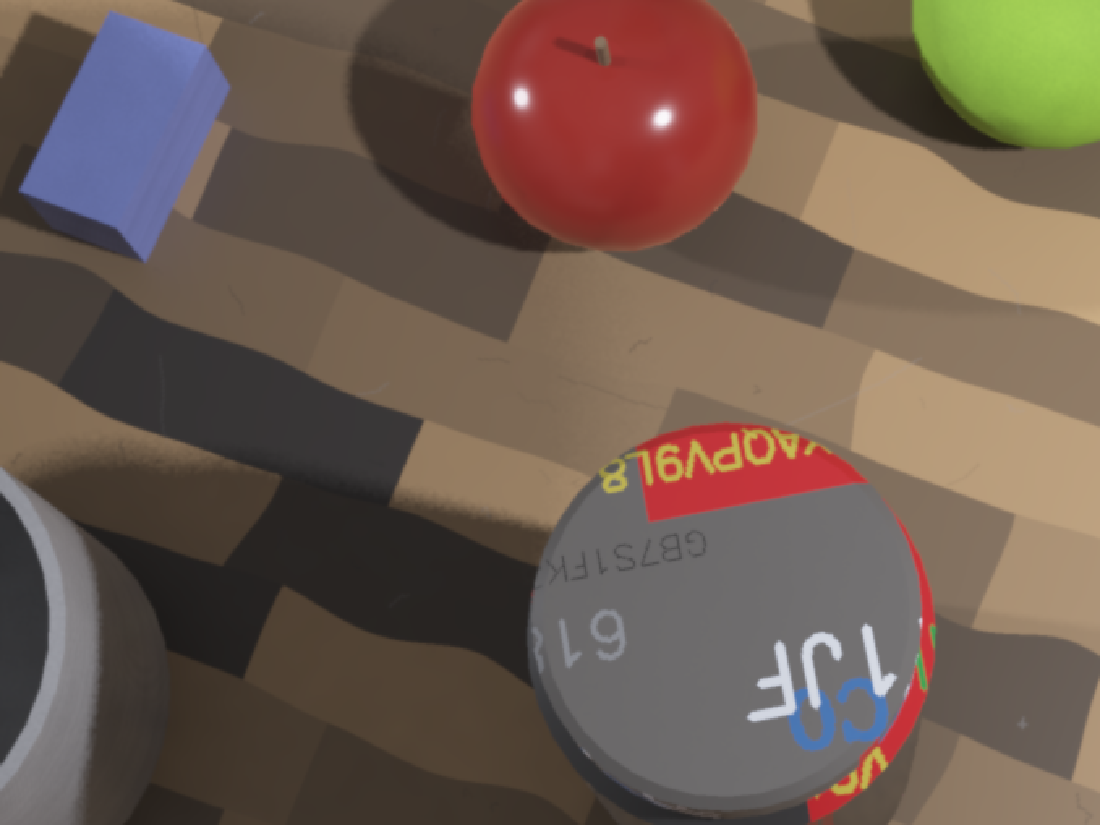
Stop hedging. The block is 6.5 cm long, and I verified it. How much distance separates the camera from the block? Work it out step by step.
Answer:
Real size = 6.5 cm, as given
Opposite edges: (78, 236), (175, 35)
Size in the image = √((175 − 78)² + (236 − 35)²) = 223 px
Focal length ≈ 2690 px
Depth = focal length × real size / size in the image = 2690 × 6.5 / 223 = 78.4 cm
